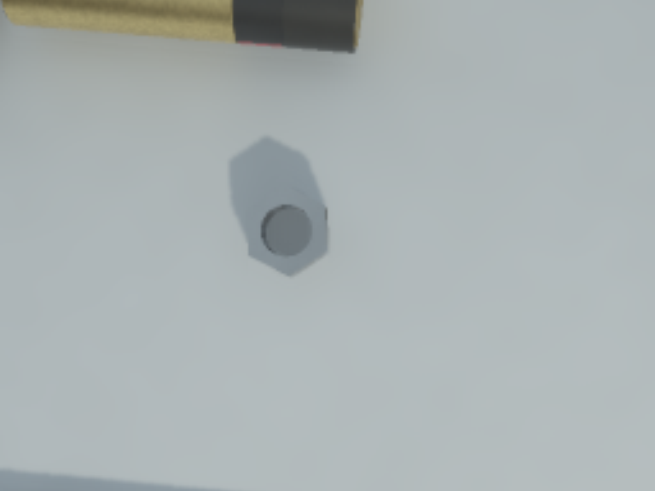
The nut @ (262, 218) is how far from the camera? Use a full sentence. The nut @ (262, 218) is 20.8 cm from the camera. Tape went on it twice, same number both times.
The distance from the camera to the nut @ (262, 218) is 20.8 cm.
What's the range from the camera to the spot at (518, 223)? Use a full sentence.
In camera coordinates, the spot at (518, 223) has a depth of 21.3 cm.
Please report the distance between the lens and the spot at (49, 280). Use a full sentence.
The spot at (49, 280) is at a depth of 21.9 cm.
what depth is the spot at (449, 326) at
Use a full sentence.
The distance between the lens and the spot at (449, 326) is 21.3 cm.
